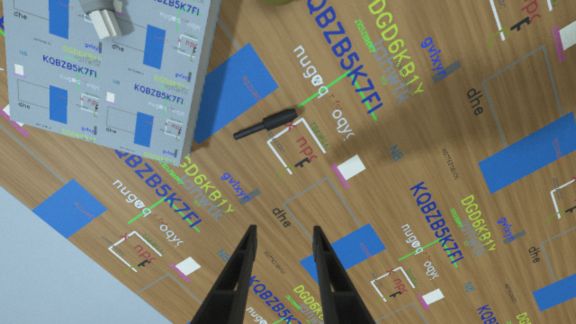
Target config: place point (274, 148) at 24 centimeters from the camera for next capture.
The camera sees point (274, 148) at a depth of 23 centimeters.
